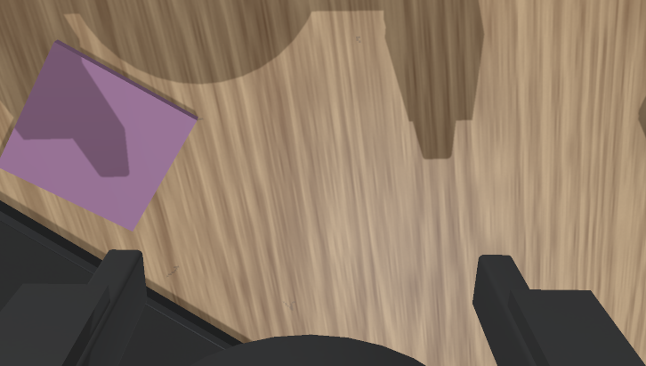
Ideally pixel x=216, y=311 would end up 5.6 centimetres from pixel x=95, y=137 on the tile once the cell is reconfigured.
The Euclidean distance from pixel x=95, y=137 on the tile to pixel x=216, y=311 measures 7.6 centimetres.
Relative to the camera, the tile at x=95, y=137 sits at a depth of 19.5 centimetres.
